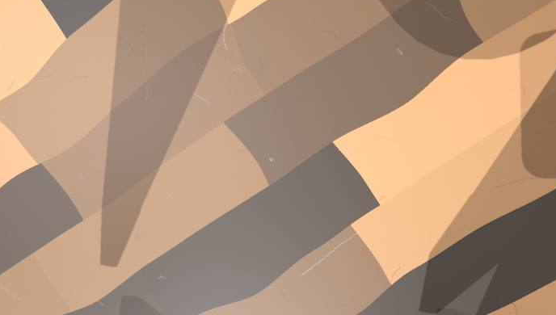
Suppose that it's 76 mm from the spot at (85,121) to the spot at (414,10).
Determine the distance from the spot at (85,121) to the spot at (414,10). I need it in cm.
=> 7.6 cm
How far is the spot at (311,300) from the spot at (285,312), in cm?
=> 0.7 cm
